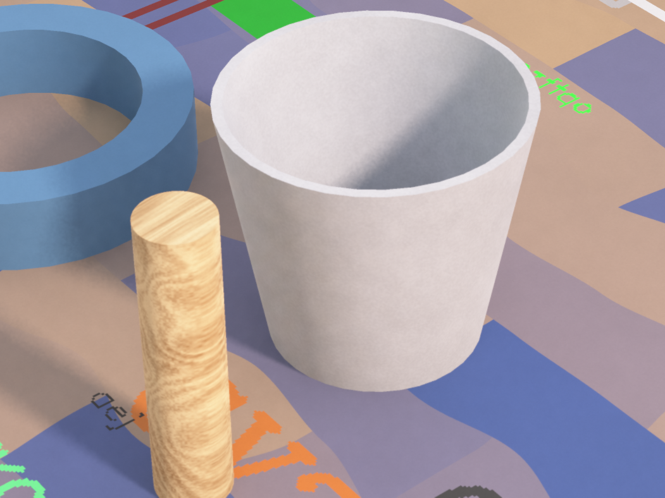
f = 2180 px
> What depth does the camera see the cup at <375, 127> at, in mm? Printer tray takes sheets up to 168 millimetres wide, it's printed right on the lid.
611
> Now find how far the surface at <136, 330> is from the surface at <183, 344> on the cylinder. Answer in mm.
92
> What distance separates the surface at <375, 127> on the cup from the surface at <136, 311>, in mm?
85
